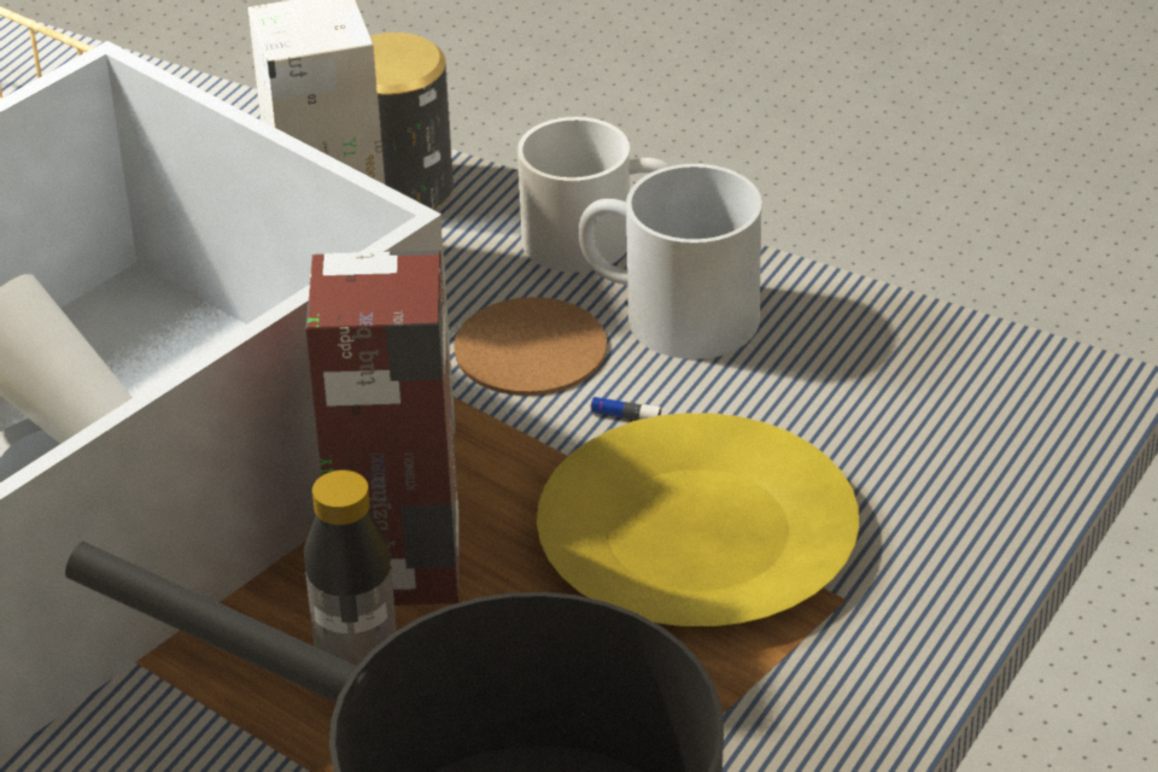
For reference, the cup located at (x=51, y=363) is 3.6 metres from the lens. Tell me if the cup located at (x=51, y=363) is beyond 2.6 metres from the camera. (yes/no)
yes
